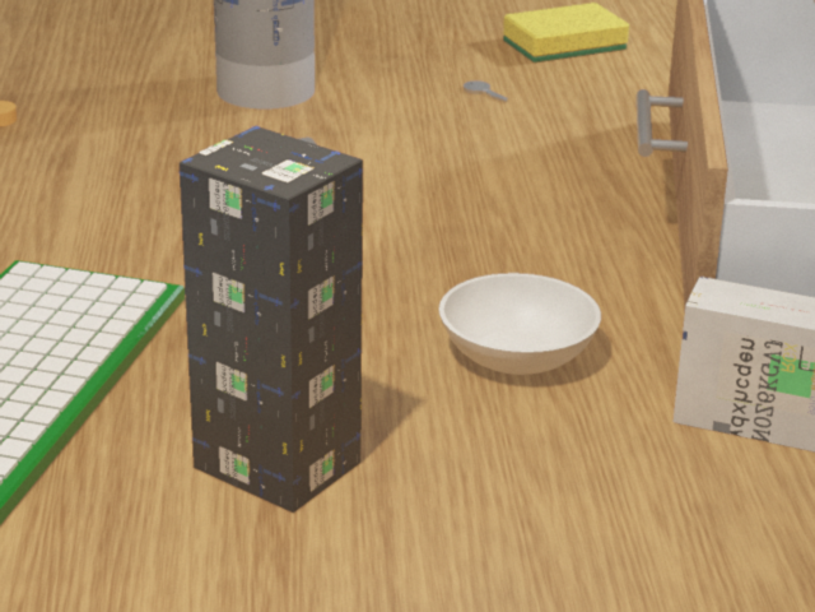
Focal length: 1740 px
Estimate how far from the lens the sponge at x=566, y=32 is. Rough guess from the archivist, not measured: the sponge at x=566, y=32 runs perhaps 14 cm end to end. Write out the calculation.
Physical span: about 11.9 cm
Edge pixels: (505, 40), (628, 24)
Span in pixels = sqrt((628 - 505)^2 + (40 - 24)^2) = 124 px
Depth = focal length * physical span / span in pixels = 1740 * 11.9 / 124 = 167.0 cm
